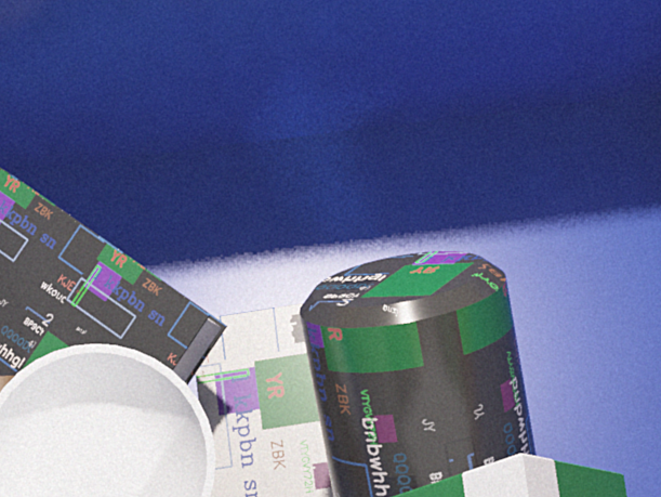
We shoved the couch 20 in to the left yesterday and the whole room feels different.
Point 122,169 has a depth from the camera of 53 in.
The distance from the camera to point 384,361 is 44 in.
